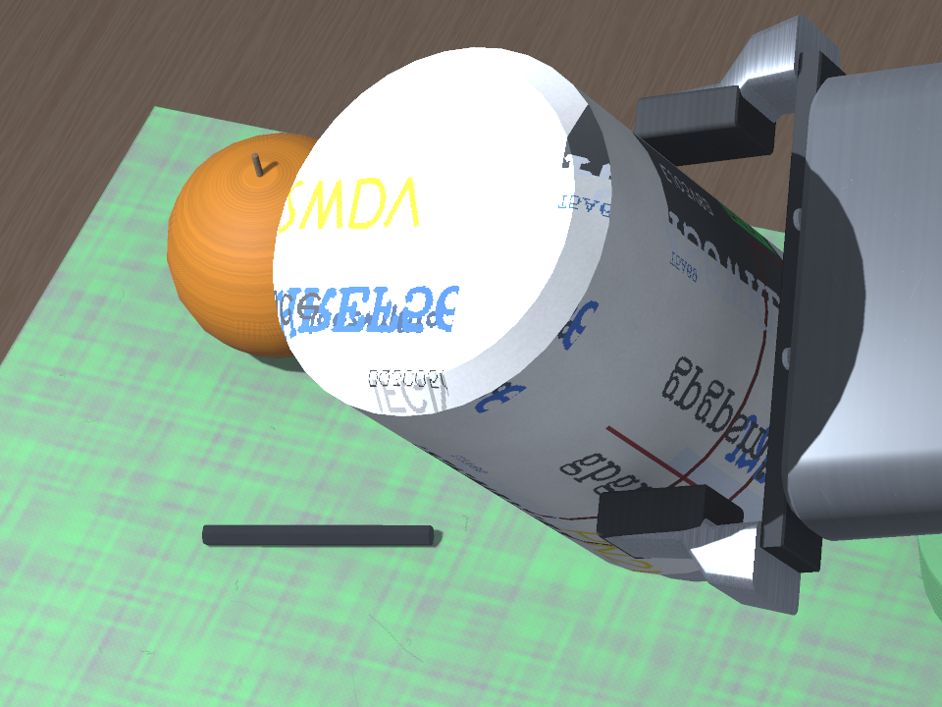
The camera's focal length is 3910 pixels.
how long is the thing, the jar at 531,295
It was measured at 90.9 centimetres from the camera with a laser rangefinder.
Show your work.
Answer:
Distance from the camera: about 90.9 cm (given)
Edges: (311, 152), (768, 429)
Span in the image = sqrt((768 - 311)^2 + (429 - 152)^2) = 534 px
Physical span = distance from the camera * span in the image / focal length = 90.9 * 534 / 3910 = 12.4 cm
